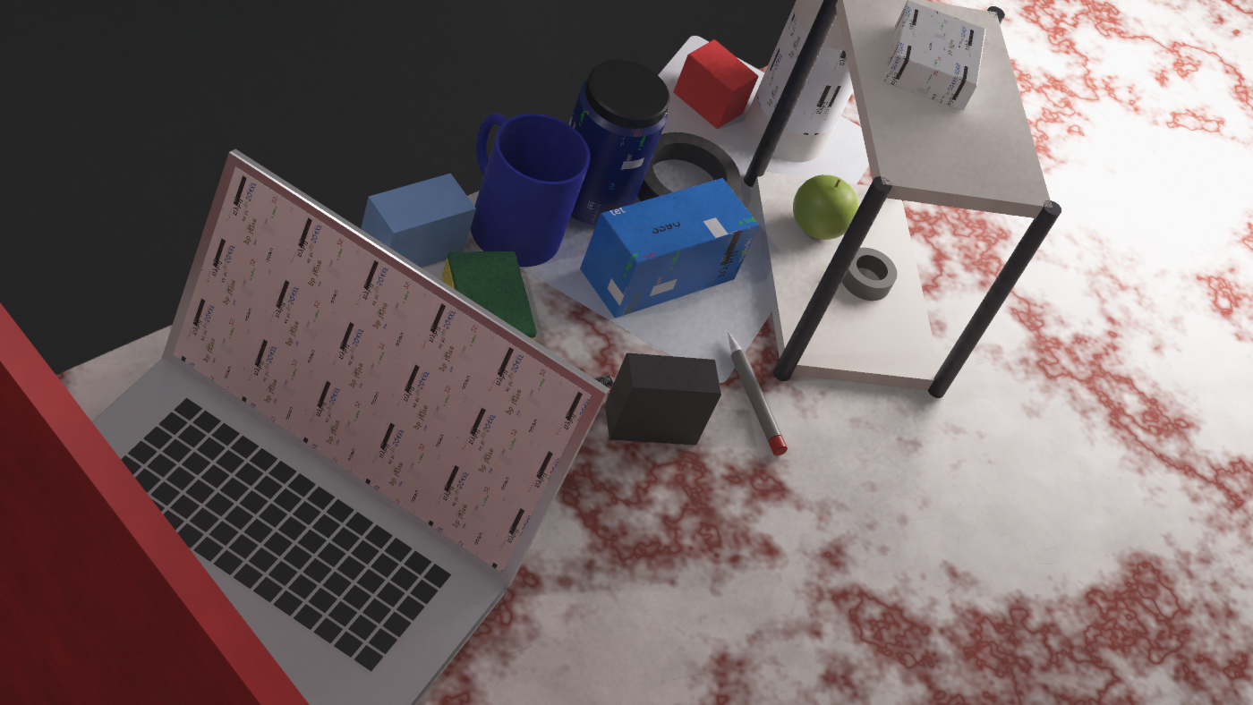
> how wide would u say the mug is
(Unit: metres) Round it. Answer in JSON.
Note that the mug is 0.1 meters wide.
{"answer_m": 0.1}
